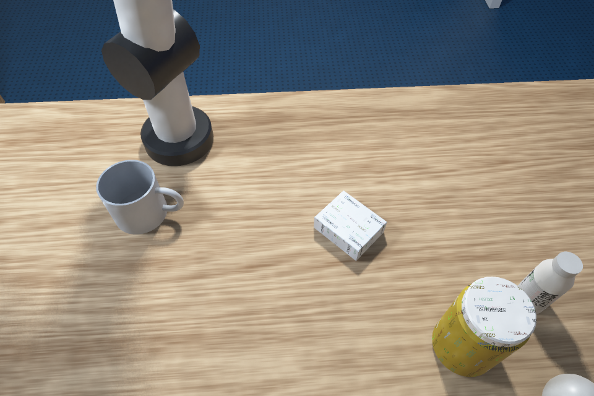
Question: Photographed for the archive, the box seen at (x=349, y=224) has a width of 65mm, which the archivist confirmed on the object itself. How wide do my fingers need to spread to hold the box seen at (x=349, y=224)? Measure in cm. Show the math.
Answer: Physical size ≈ 6.5 cm (given)
Answer: 6.5 cm
